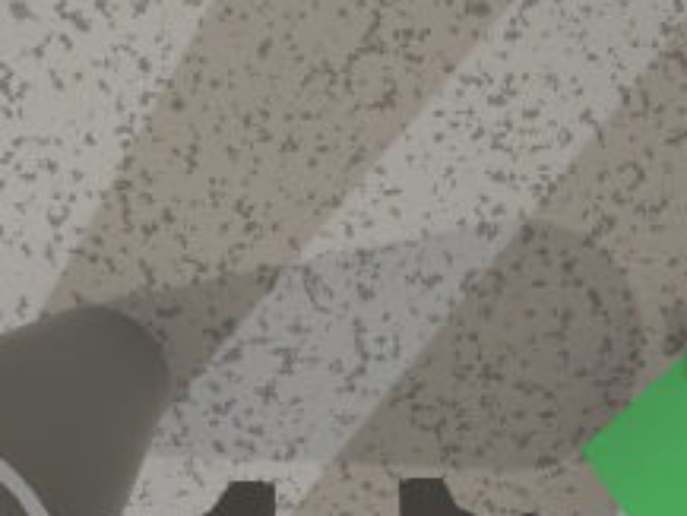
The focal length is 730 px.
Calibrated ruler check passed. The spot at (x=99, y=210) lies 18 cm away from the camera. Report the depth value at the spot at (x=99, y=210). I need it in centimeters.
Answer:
18 cm
